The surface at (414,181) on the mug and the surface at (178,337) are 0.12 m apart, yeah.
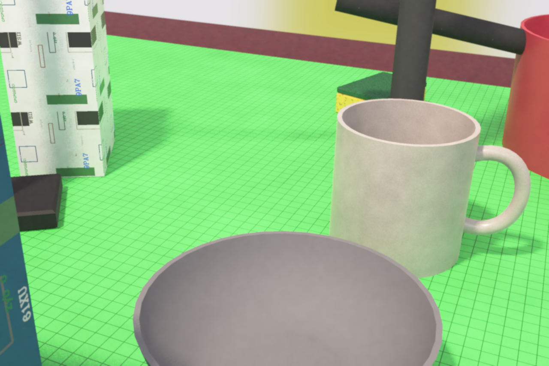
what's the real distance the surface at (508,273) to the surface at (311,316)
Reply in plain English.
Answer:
I get 0.106 m.
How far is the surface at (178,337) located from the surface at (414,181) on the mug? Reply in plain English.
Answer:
Straight line: 0.12 m.
